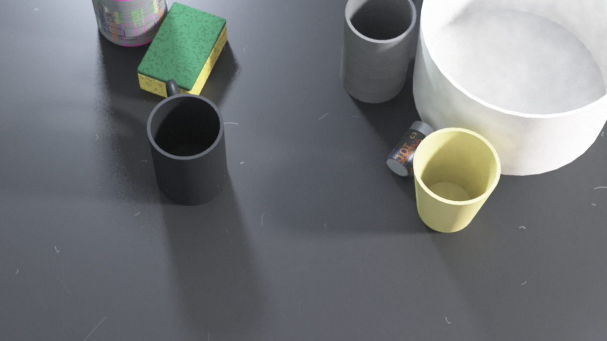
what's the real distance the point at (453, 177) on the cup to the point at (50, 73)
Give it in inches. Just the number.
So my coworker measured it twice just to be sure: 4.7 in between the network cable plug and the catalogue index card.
16.2
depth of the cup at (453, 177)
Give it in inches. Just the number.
45.6
